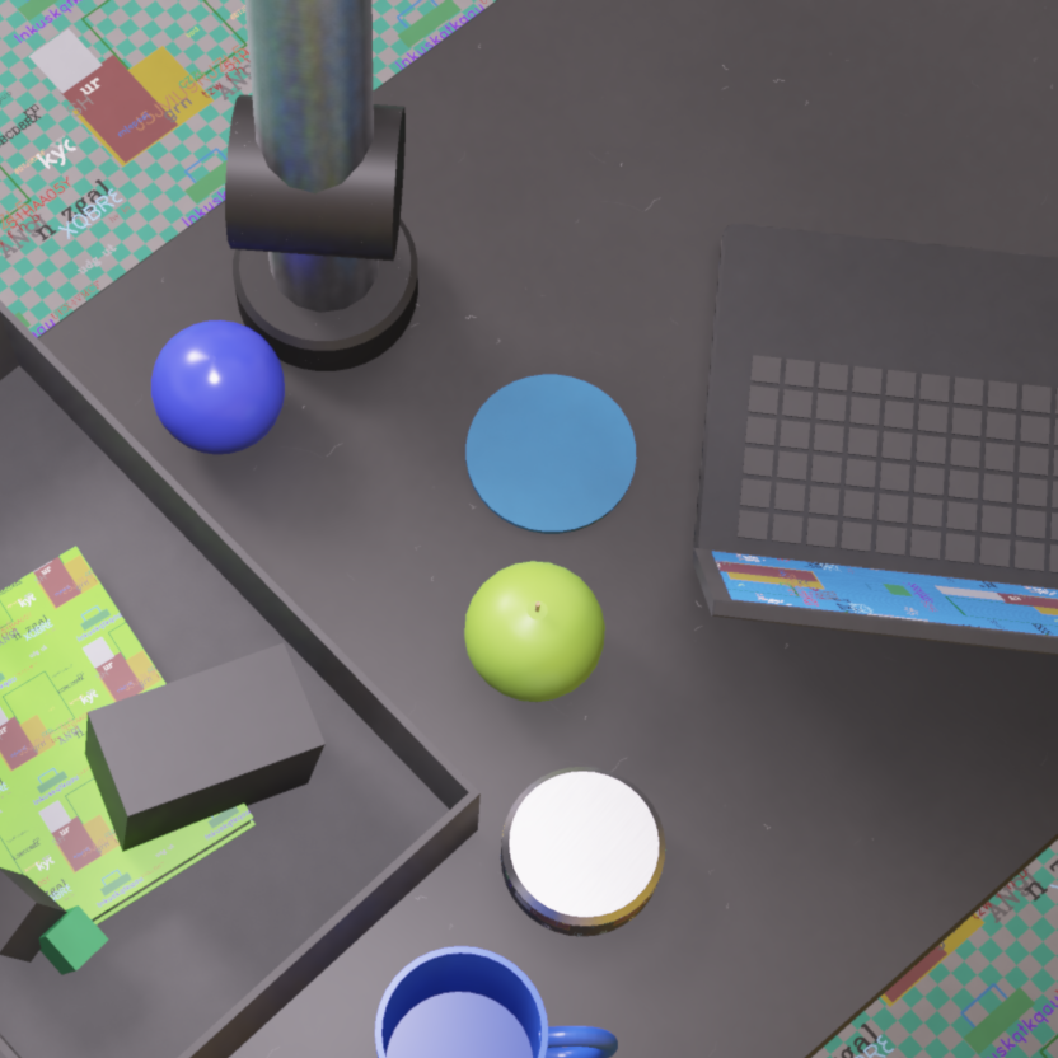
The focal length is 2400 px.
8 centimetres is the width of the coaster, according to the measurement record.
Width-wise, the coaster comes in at 8 centimetres.
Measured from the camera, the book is 108 centimetres away.
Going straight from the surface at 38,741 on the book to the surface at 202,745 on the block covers 11 centimetres.
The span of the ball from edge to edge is 6 centimetres.
